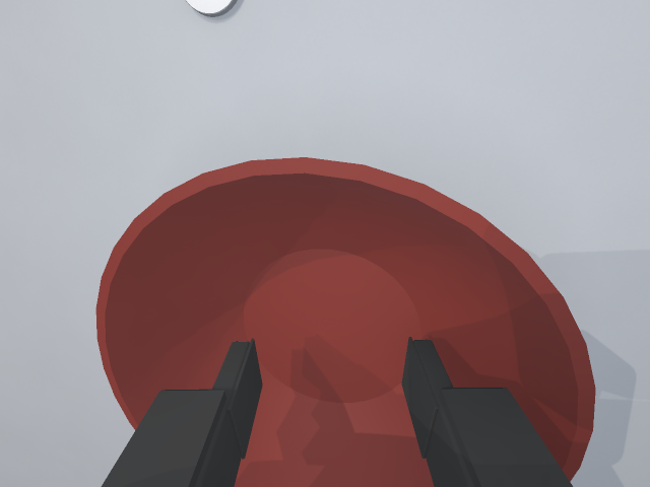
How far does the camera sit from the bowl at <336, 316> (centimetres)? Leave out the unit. 10
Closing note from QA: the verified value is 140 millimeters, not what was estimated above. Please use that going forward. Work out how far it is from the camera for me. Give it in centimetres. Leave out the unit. 14
